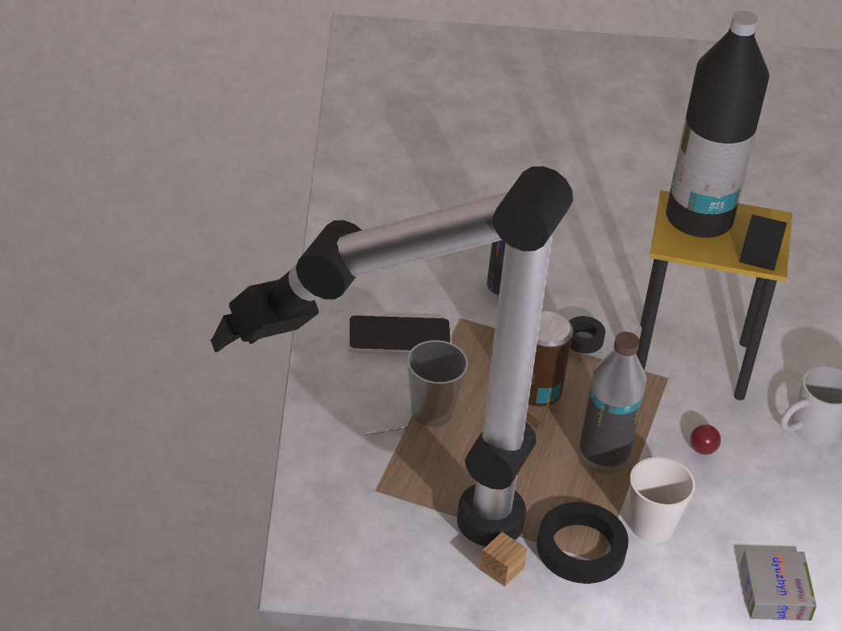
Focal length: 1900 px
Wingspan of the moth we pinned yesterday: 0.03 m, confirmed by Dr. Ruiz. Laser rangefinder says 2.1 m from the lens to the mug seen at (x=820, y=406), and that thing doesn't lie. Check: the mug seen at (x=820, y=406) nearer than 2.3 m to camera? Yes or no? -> yes
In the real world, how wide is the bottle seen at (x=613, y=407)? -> 0.05 m
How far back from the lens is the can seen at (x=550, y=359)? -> 2.11 m
